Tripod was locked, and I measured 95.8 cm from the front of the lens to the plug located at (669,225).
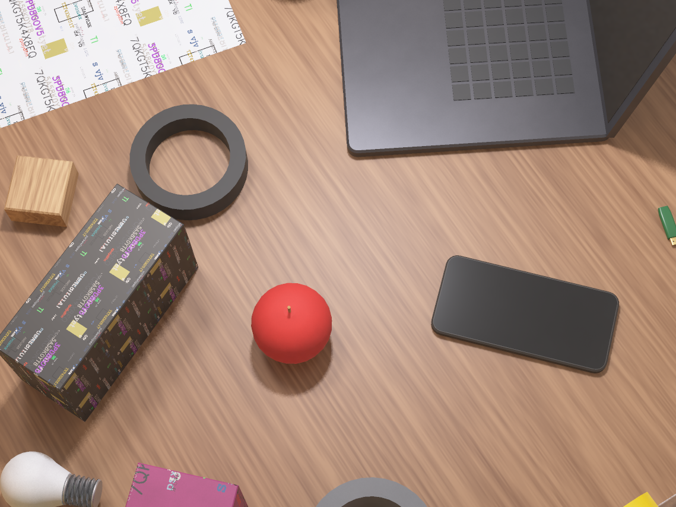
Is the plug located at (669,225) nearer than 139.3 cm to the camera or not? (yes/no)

yes

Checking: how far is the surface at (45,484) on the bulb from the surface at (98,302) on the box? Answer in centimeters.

12.4 cm

